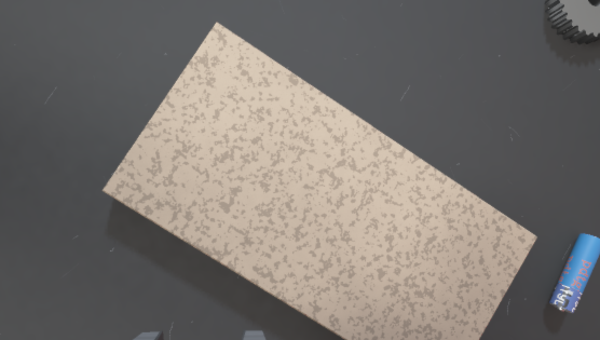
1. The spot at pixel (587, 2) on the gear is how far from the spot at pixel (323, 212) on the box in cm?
around 21.9 cm
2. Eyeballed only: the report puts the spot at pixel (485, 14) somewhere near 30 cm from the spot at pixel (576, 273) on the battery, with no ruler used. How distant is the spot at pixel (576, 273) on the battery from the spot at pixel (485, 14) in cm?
around 17.7 cm
